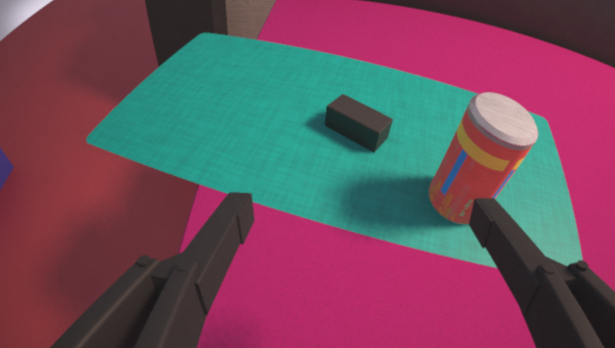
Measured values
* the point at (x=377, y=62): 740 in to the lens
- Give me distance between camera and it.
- Roughly 19.5 in. The 740 in figure must have the wrong number or unit.
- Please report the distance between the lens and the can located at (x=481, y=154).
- About 9.1 in from the camera.
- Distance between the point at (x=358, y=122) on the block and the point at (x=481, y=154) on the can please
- It comes to 5.8 in.
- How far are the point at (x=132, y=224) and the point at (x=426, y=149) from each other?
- Somewhere around 52.4 in.
